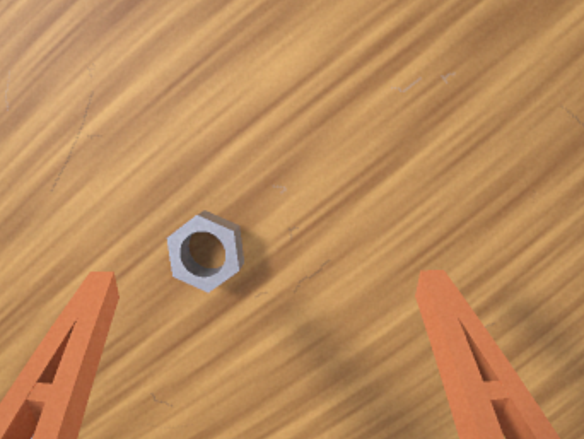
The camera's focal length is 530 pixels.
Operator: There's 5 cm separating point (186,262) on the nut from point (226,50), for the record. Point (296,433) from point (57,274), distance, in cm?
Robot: 7.5
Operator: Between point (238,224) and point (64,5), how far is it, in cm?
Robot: 7.1
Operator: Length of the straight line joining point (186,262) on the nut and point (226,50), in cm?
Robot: 5
